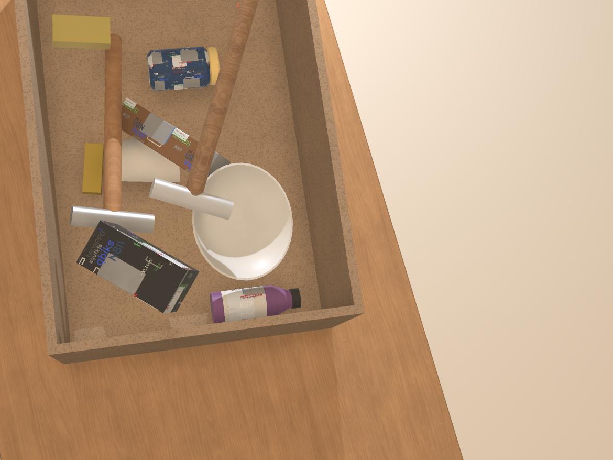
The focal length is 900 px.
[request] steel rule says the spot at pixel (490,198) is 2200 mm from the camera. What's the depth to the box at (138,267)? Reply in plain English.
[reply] The distance from the camera to the box at (138,267) is 1160 mm.
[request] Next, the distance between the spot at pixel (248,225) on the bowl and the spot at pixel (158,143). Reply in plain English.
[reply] The Euclidean distance from the spot at pixel (248,225) on the bowl to the spot at pixel (158,143) measures 177 mm.
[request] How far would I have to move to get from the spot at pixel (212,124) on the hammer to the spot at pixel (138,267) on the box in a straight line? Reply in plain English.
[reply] Going straight from the spot at pixel (212,124) on the hammer to the spot at pixel (138,267) on the box covers 223 mm.
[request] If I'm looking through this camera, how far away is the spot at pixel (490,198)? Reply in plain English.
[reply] Measured from the camera, the spot at pixel (490,198) is 2200 mm away.
